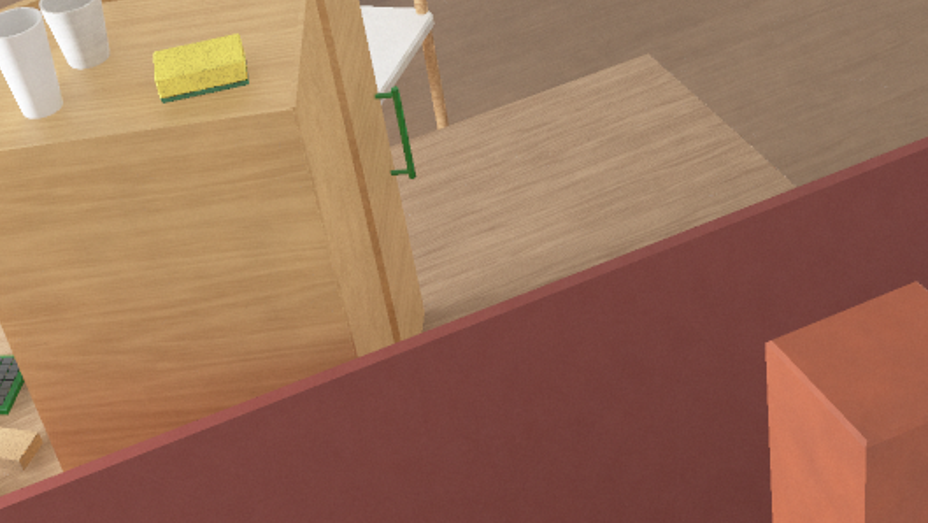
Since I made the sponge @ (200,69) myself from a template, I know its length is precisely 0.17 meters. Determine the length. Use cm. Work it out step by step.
Actual span = 17.0 cm (from the question)
There's nothing to calculate: the length is 17.0 cm.
